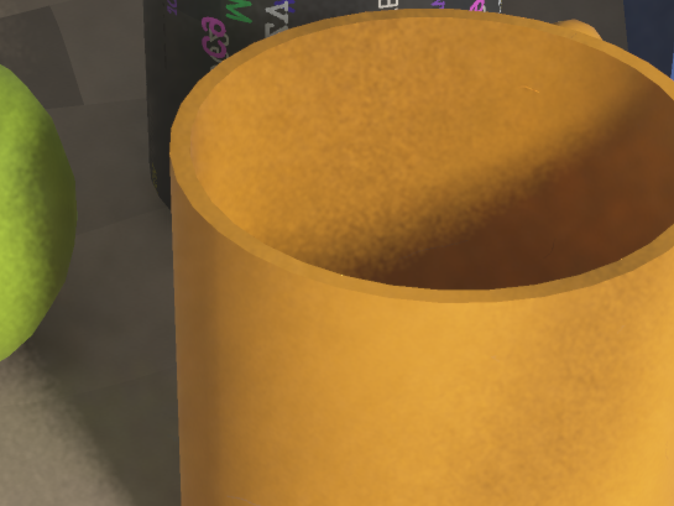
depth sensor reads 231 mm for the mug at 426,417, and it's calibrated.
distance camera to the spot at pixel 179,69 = 313 mm
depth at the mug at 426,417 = 231 mm
